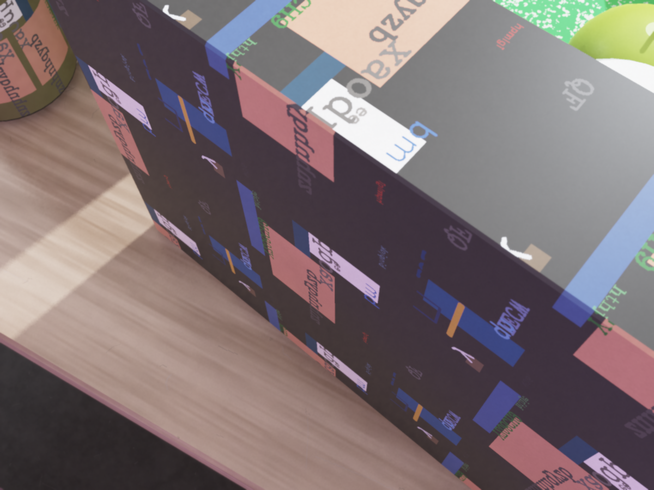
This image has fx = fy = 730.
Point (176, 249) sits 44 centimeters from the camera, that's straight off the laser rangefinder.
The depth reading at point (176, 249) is 44 centimeters.
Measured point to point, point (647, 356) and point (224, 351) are 27.6 centimeters apart.
